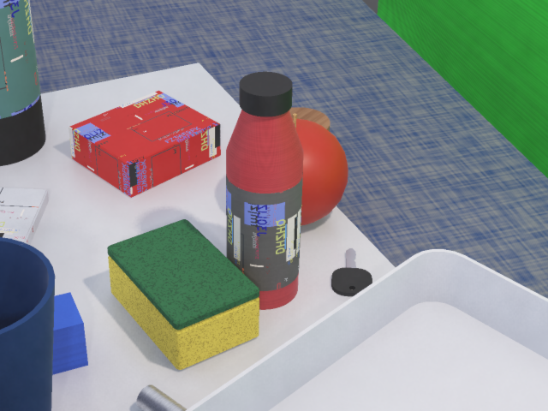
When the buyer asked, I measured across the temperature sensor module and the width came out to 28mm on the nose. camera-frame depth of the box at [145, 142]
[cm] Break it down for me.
Real span ≈ 9.9 cm
Edge pixels: (86, 167), (208, 118)
Span in pixels = √((208 - 86)² + (167 - 118)²) = 131 px
Focal length ≈ 1020 px
Distance = focal length · real span / span in pixels = 1020 · 9.9 / 131 = 77.1 cm
